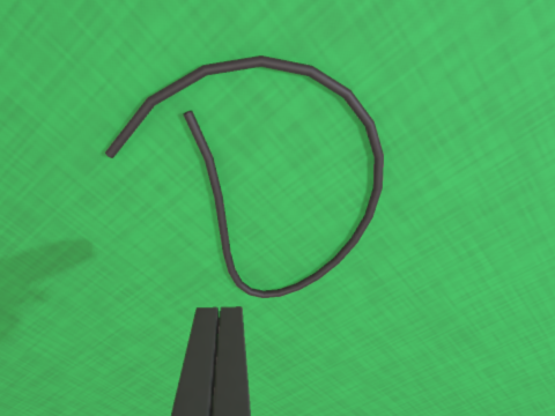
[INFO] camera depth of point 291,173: 7.3 in.
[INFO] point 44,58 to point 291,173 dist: 4.9 in.
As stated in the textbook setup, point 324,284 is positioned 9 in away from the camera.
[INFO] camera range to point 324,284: 9 in.
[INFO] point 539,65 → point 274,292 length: 6.9 in.
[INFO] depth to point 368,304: 9.5 in.
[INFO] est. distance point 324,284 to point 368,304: 1.4 in.
